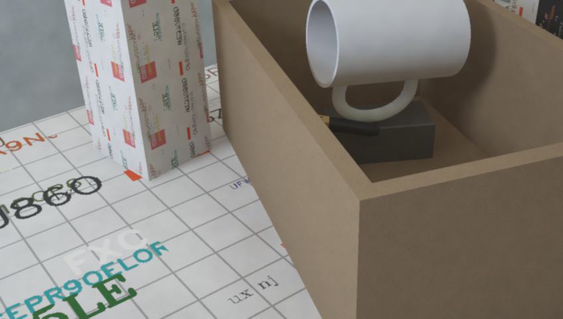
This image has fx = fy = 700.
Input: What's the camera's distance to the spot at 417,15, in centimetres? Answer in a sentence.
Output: The range from the camera to the spot at 417,15 is 49.4 centimetres.
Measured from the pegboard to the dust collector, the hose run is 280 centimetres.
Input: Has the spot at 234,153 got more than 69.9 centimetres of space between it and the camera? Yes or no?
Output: no
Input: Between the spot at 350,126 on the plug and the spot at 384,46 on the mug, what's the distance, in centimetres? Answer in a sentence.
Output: Taking depth into account, the spot at 350,126 on the plug and the spot at 384,46 on the mug are 7.5 centimetres apart.
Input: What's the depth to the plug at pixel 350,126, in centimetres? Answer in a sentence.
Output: The camera sees the plug at pixel 350,126 at a depth of 53.8 centimetres.
